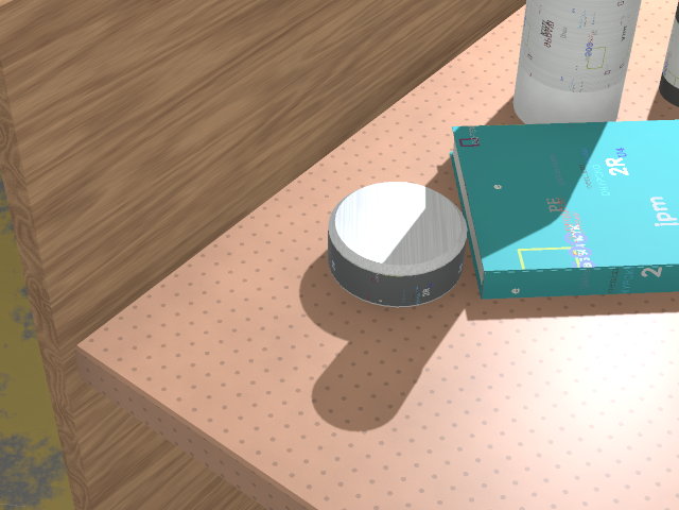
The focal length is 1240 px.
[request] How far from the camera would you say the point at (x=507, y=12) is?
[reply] Approx. 99 centimetres.
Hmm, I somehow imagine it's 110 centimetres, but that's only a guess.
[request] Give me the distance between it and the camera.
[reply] Approx. 99 centimetres.
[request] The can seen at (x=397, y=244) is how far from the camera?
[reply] Approx. 74.3 centimetres.
